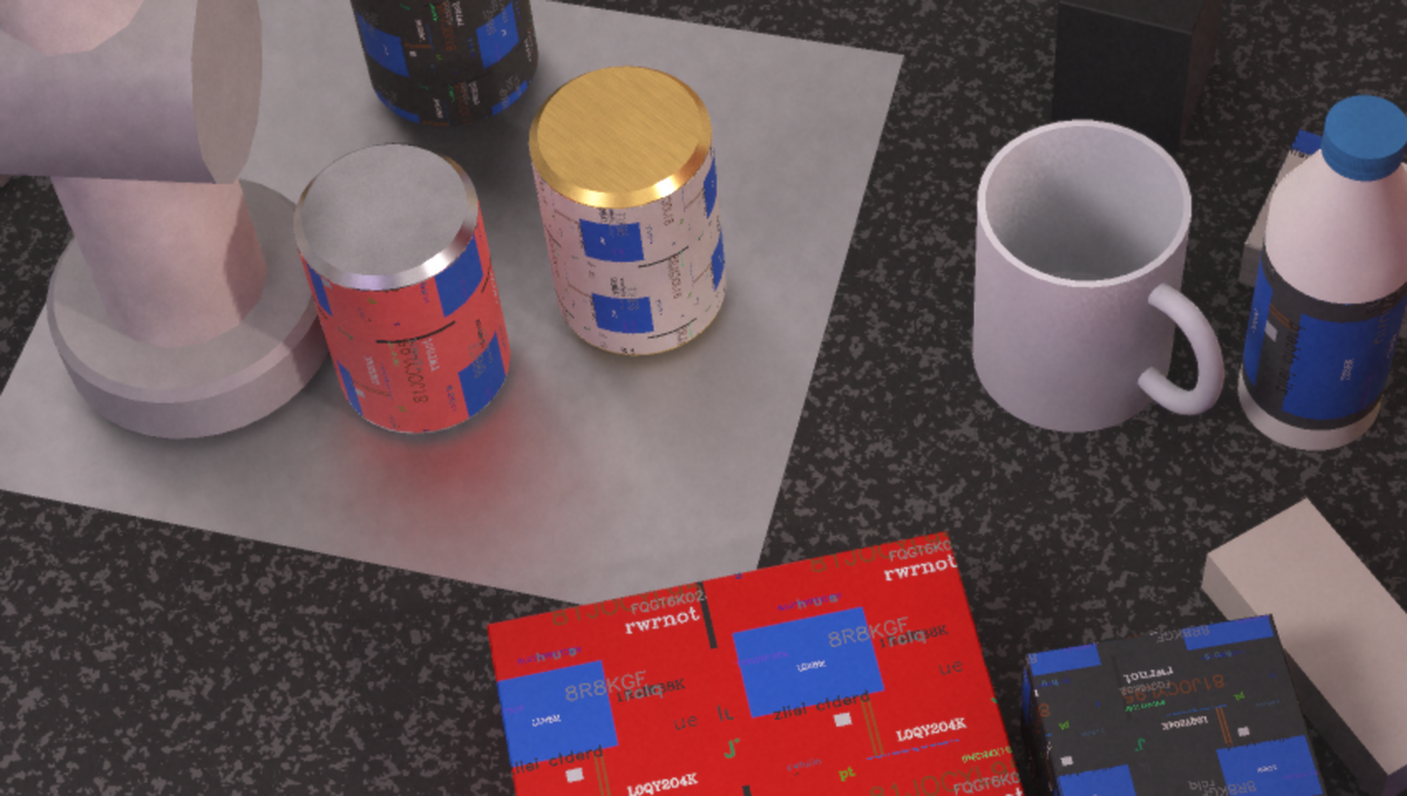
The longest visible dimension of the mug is 128 millimetres.
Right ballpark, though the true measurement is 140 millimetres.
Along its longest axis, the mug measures 140 millimetres.
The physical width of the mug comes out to 94 millimetres.
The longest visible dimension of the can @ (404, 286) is 137 millimetres.
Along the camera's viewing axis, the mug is 1227 millimetres out.
